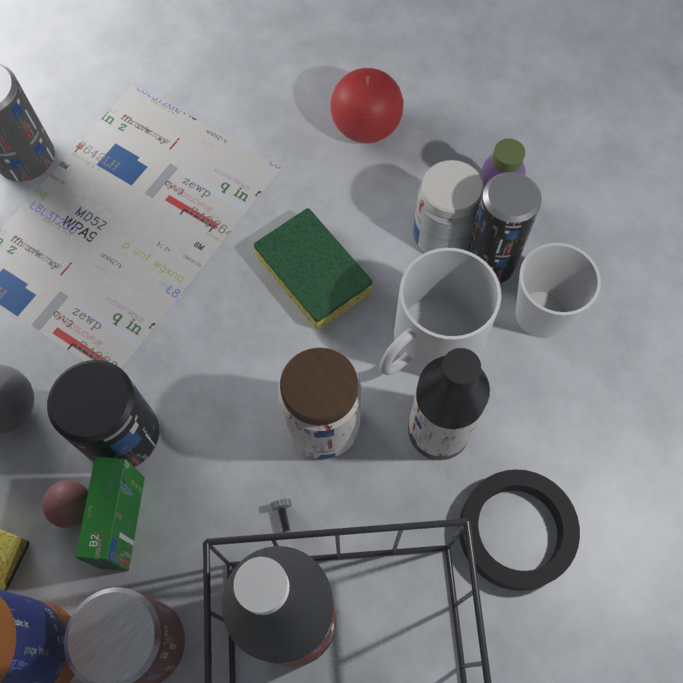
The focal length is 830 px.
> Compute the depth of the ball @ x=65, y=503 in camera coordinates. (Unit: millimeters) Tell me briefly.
Roughly 741 mm.
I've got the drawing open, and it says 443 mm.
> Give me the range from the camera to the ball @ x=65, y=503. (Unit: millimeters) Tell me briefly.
443 mm from the camera.
